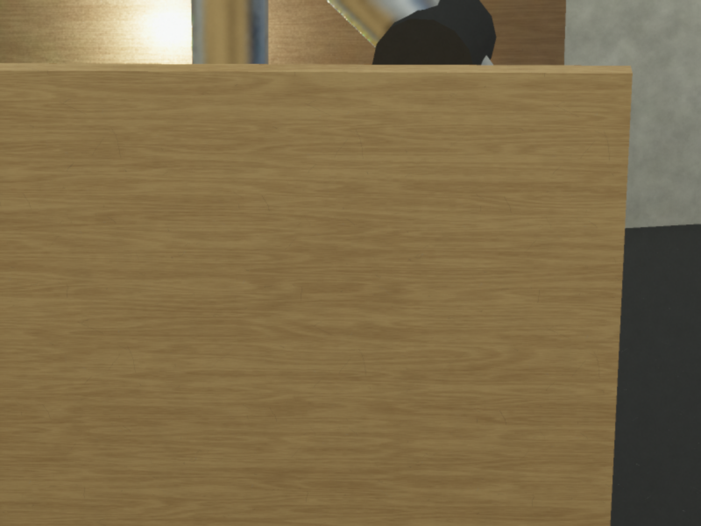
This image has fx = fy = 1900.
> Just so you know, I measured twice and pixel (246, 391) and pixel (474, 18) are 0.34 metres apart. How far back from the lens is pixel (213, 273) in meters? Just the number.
1.4
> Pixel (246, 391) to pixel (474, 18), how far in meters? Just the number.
0.34
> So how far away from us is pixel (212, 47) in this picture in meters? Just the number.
1.51
